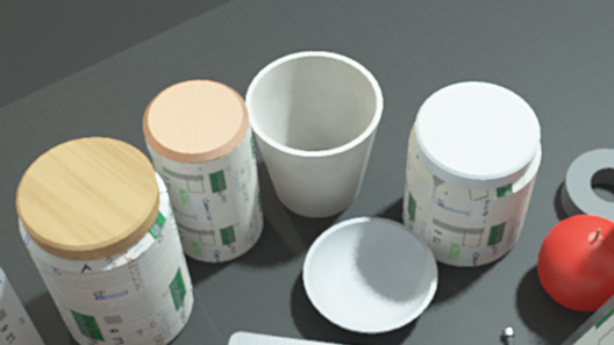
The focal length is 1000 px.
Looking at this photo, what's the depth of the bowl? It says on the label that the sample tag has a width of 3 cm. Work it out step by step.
Physical size ≈ 9.0 cm
Opposite edges: (304, 274), (436, 274)
Apparent size = 436 - 304 = 132 px
Depth = focal length × physical size / apparent size = 1000 × 9.0 / 132 = 68.2 cm
